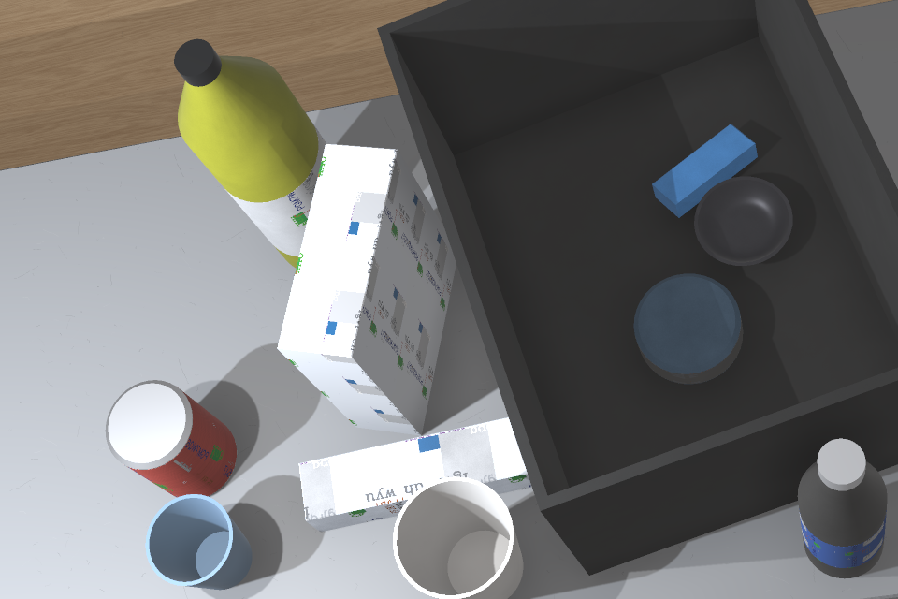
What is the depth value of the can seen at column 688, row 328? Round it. approx. 51 in
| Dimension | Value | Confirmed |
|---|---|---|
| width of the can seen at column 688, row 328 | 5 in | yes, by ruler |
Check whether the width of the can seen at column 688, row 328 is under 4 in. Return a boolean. false
